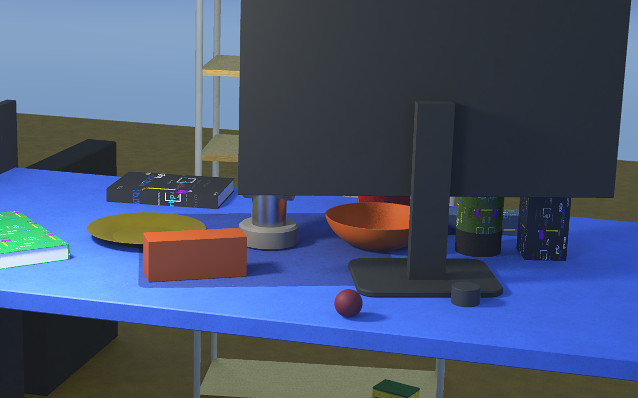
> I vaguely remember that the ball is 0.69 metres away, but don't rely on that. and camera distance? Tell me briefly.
1.79 metres from the camera.
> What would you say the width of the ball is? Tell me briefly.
Just about 0.04 metres.
